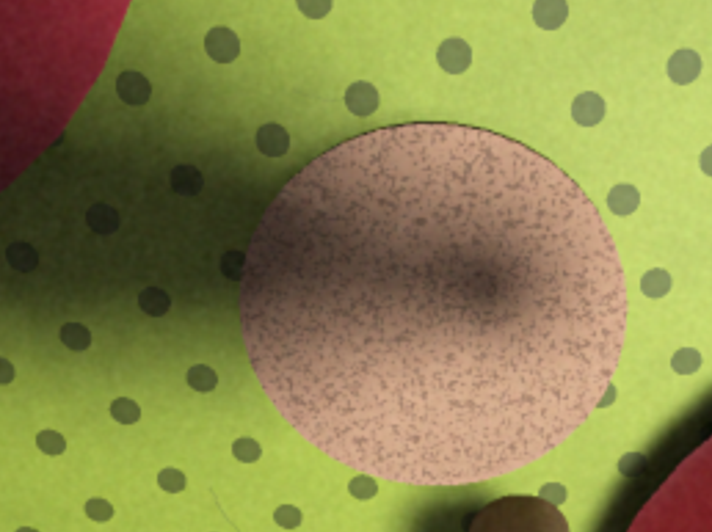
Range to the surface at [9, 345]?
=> About 23.6 centimeters from the camera.
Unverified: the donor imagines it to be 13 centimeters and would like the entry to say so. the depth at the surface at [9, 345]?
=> Around 23.6 centimeters.
